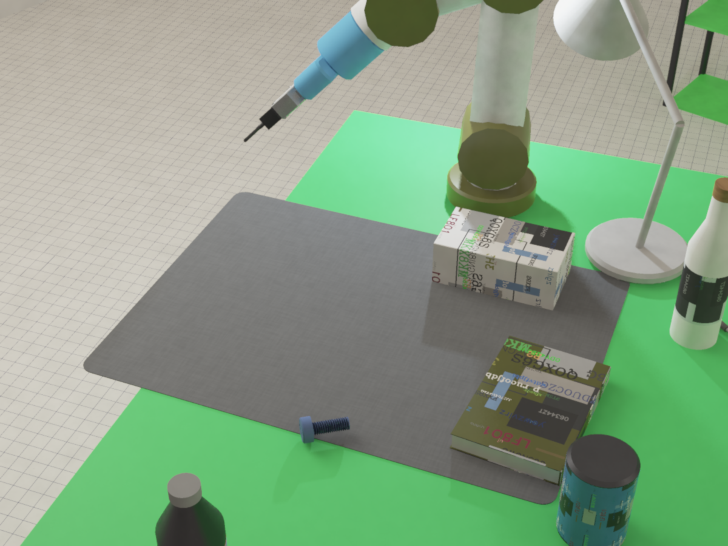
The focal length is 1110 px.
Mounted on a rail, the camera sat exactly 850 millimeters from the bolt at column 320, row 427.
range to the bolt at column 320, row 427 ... 850 millimeters.
